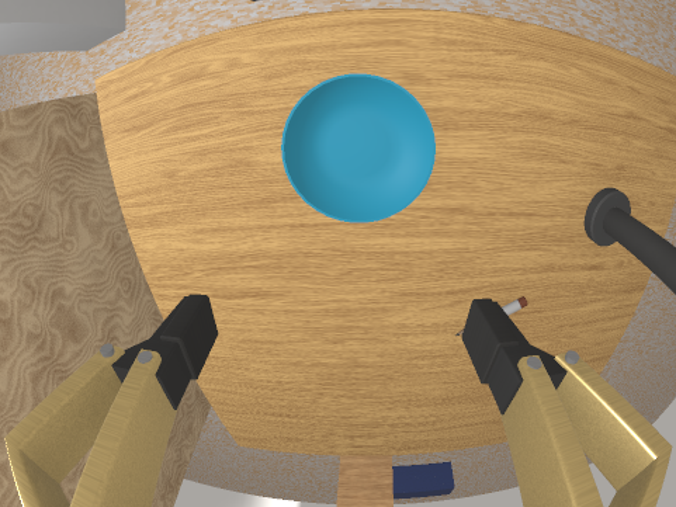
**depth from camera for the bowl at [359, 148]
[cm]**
33.4

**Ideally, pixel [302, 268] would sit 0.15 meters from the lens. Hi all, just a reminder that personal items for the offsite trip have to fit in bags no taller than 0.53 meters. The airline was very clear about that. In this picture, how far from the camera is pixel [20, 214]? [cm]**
29.3

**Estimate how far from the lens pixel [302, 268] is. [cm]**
42.2

